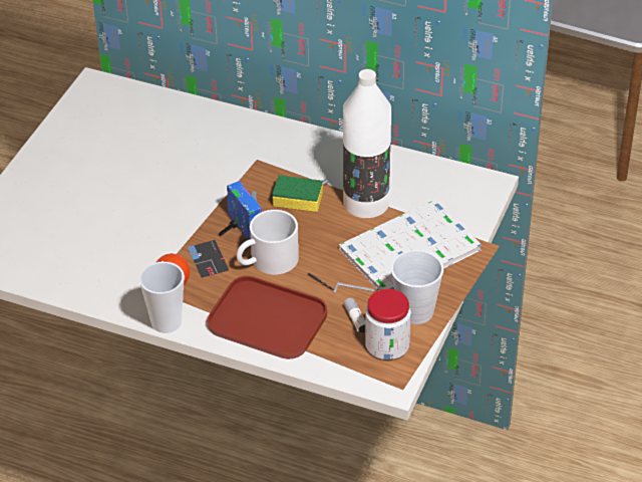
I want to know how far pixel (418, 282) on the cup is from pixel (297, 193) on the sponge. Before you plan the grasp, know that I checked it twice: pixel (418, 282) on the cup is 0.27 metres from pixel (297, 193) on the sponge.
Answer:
0.27 metres
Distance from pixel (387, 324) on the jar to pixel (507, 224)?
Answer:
0.57 metres
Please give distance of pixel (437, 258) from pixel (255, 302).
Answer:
0.28 metres
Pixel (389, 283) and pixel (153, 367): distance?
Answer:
0.96 metres
